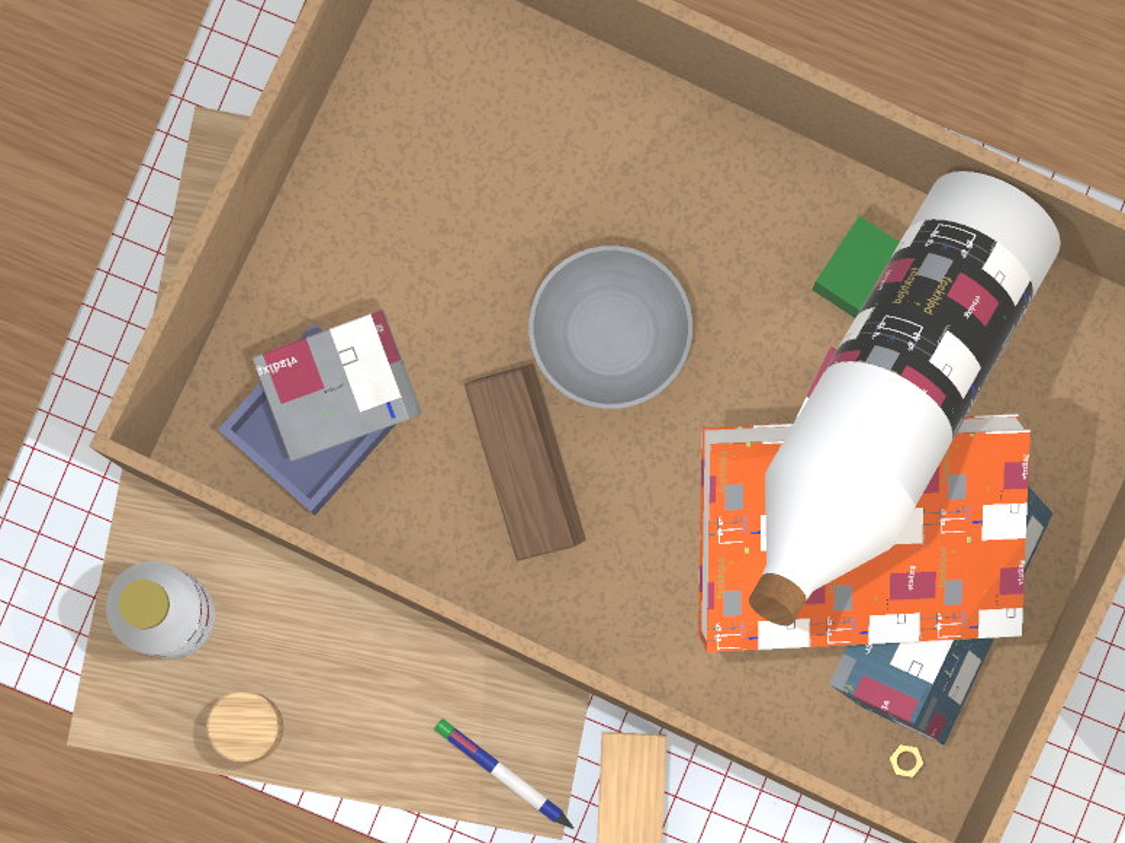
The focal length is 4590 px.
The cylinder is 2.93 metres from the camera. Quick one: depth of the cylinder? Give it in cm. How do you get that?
Distance = 293.0 cm (given)
No estimate is needed, so the answer is 293.0 cm.
